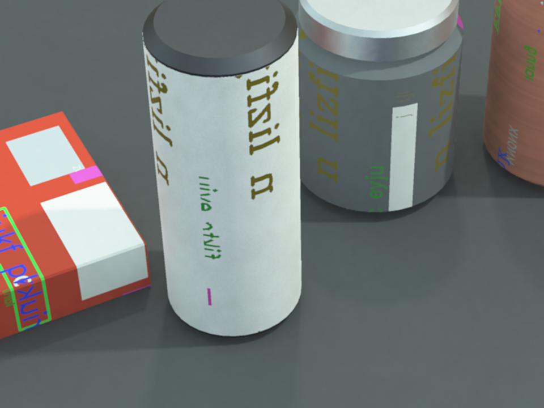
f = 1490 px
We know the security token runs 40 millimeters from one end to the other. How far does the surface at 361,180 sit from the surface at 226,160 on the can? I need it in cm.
11.1
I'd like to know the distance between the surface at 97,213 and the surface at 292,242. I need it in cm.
8.8
